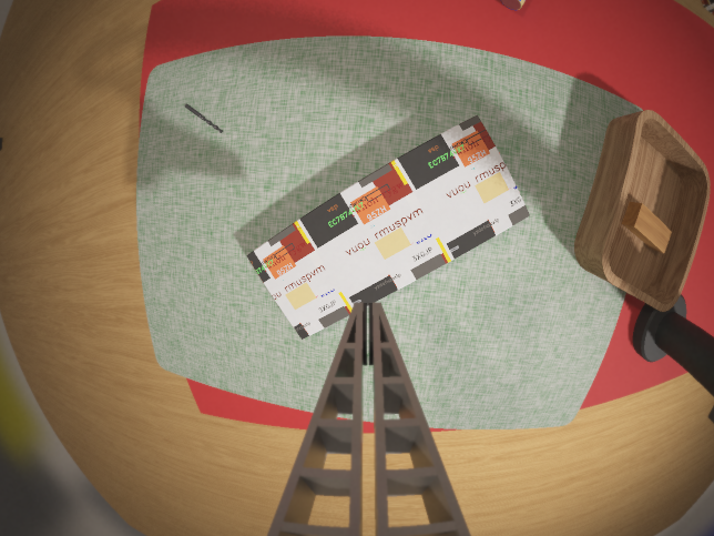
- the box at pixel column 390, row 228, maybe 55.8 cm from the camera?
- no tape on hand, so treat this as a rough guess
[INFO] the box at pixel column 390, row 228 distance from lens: 21.7 cm
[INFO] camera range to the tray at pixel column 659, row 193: 18.5 cm
